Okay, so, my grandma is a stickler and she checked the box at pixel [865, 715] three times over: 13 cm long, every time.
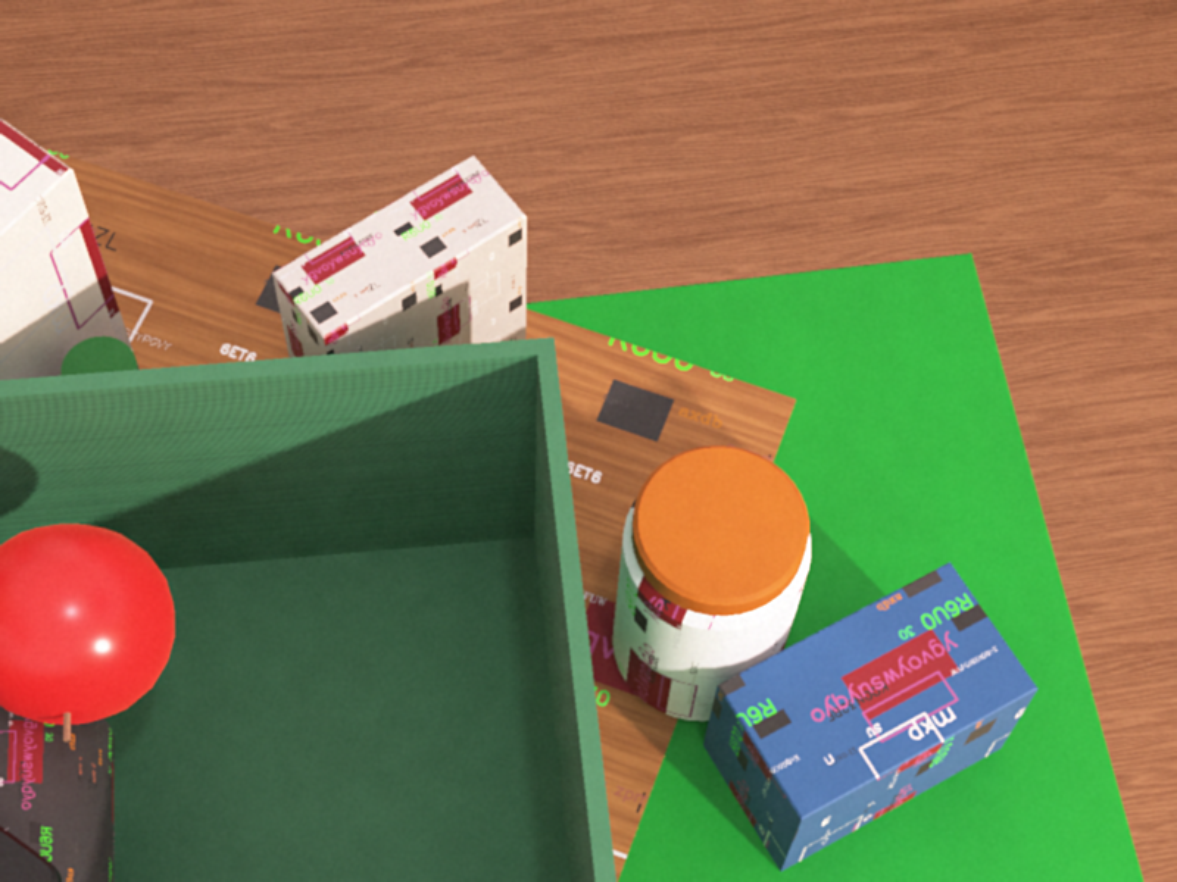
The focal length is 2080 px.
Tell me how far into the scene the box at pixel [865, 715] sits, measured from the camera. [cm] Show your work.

True size ≈ 13.0 cm (your figure)
Endpoints: (731, 788), (1001, 636)
Size in the image = √((1001 - 731)² + (788 - 636)²) = 310 px
Depth = focal length · true size / size in the image = 2080 · 13.0 / 310 = 87.2 cm
